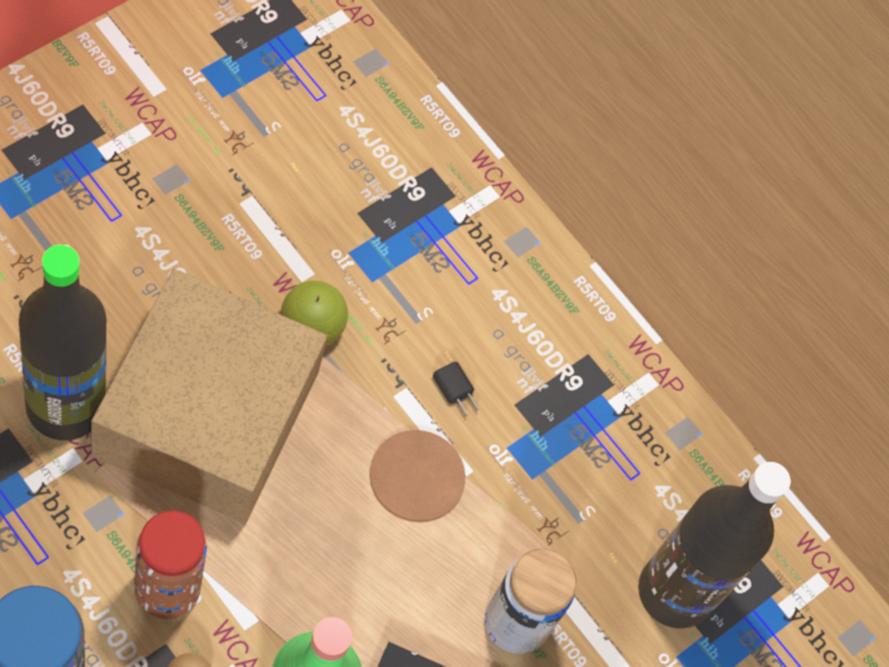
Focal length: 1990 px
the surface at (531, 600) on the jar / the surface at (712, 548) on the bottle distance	0.16 m.
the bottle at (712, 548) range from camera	1.72 m.
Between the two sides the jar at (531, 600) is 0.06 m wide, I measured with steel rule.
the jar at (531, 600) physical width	0.06 m.
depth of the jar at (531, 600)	1.71 m.
